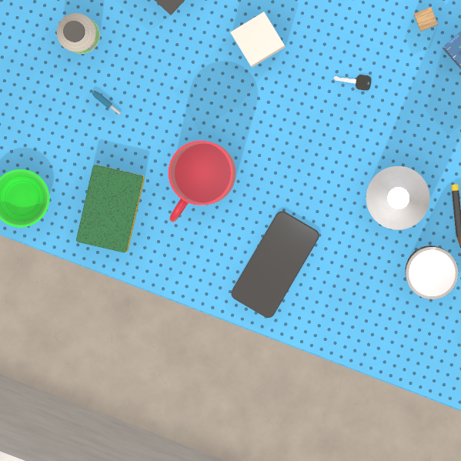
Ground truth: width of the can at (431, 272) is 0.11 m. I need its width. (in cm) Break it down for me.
Physical span = 11.0 cm (as stated)
No estimate is needed, so the answer is 11.0 cm.
